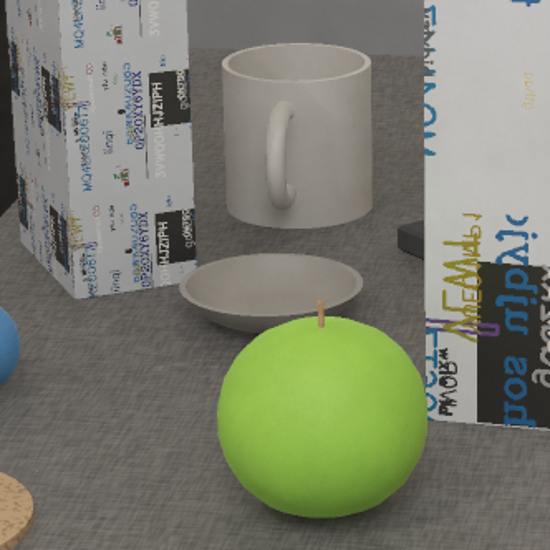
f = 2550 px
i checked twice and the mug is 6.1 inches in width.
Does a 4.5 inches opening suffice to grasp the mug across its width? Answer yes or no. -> no
